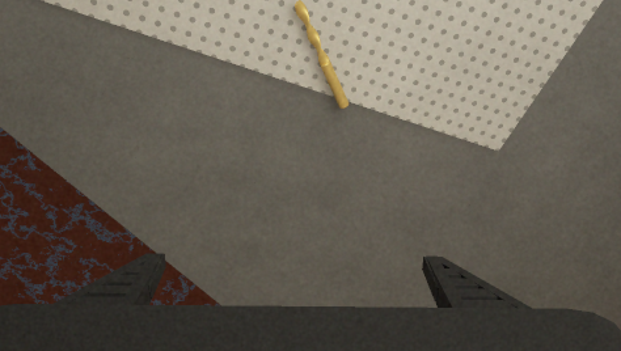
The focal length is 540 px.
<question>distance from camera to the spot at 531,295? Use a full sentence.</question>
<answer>Relative to the camera, the spot at 531,295 sits at a depth of 0.632 m.</answer>
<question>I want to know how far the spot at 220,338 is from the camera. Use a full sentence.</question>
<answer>The distance from the camera to the spot at 220,338 is 0.09 m.</answer>
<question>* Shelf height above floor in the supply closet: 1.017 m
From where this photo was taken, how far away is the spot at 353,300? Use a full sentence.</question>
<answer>Along the camera's viewing axis, the spot at 353,300 is 0.611 m out.</answer>
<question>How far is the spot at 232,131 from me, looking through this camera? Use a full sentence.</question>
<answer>The camera is separated from the spot at 232,131 by 0.471 m.</answer>
